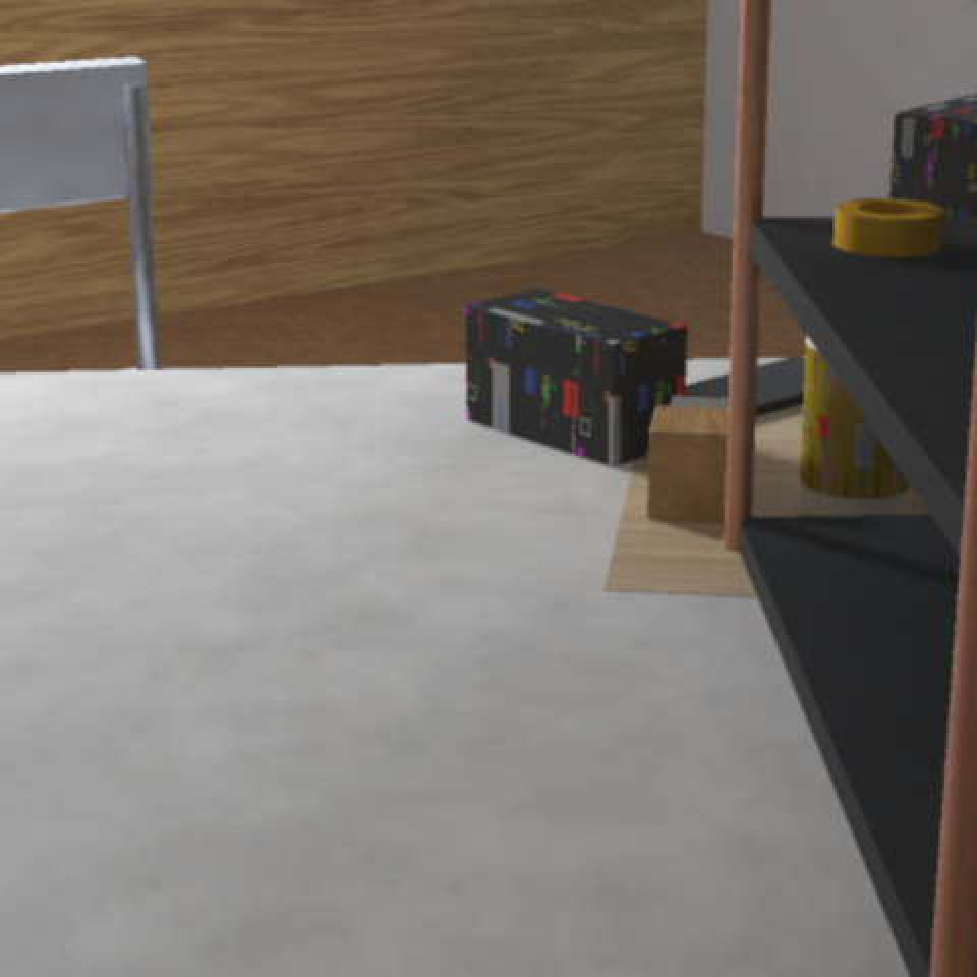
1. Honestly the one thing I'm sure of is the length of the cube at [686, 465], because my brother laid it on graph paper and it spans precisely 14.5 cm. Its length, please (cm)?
It's 14.5 cm, as stated.
